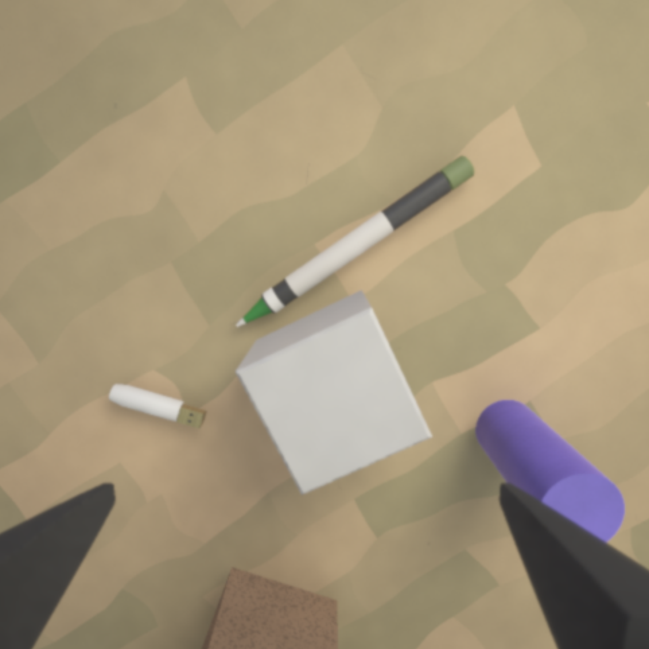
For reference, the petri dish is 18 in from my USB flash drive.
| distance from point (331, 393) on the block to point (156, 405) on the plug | 4 in |
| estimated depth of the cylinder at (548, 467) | 7 in |
